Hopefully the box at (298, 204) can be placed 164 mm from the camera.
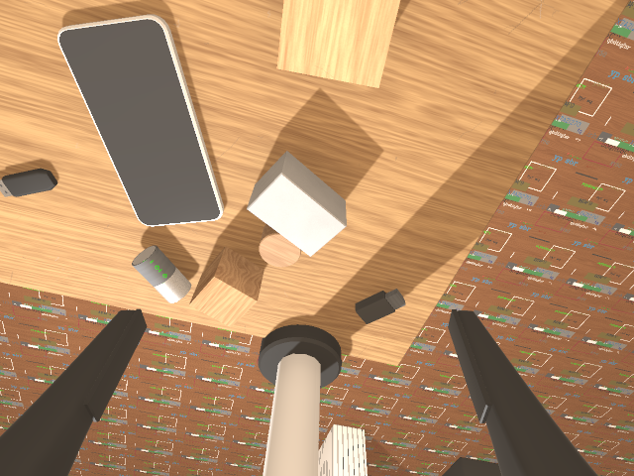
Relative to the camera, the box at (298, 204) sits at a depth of 291 mm.
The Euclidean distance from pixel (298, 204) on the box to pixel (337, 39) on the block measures 116 mm.
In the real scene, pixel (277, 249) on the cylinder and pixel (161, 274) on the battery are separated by 109 mm, point to point.
